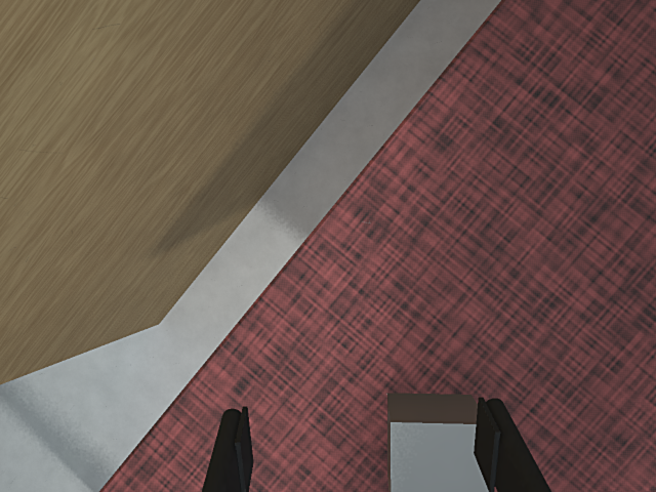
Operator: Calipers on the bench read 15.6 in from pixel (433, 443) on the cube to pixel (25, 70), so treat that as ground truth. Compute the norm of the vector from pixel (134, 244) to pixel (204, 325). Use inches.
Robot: about 20.8 in
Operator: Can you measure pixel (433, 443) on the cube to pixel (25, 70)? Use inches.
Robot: 15.6 in
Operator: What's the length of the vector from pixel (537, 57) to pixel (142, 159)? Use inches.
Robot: about 18.5 in
